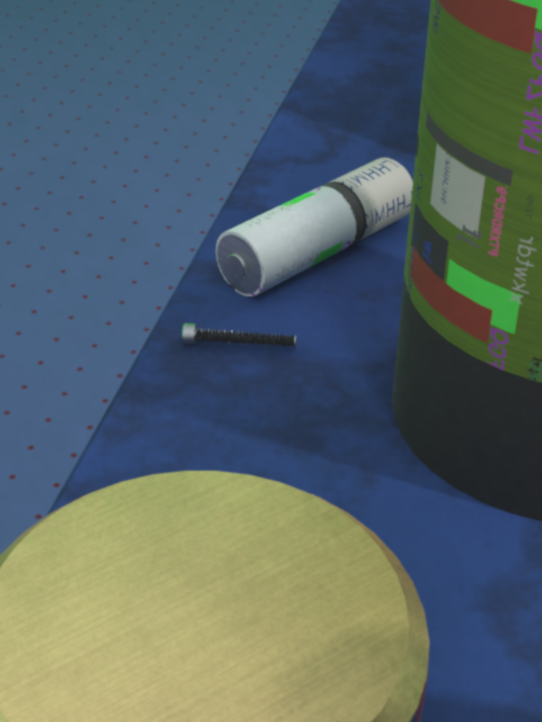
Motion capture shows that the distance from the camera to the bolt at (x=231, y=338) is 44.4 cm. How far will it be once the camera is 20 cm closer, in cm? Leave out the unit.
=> 24.4
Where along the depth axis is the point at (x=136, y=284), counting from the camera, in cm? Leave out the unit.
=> 226.1
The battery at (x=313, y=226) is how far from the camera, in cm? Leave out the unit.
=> 47.5
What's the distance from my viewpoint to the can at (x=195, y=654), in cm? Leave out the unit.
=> 27.5
